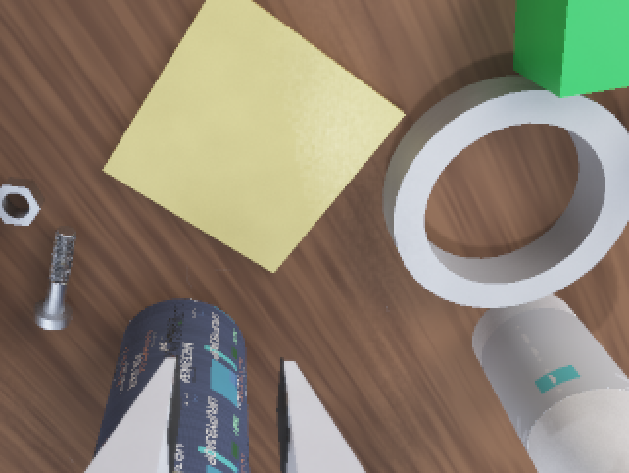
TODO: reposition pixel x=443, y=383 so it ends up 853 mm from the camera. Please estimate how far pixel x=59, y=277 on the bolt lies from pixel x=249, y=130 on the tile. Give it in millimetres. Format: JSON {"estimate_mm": 115}
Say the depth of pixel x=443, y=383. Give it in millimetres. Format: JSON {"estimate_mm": 366}
